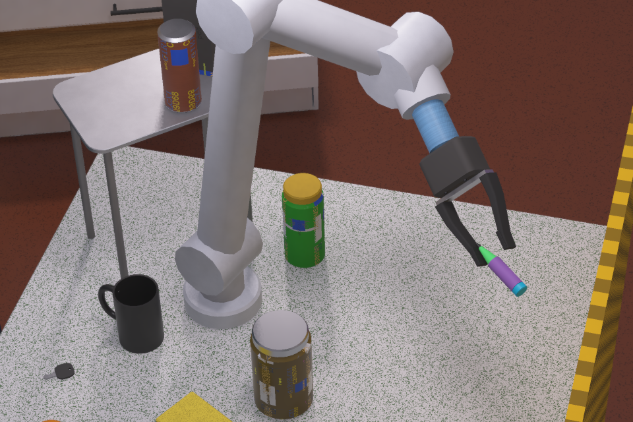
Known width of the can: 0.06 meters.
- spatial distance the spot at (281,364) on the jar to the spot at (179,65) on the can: 0.51 meters
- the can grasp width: 0.06 meters
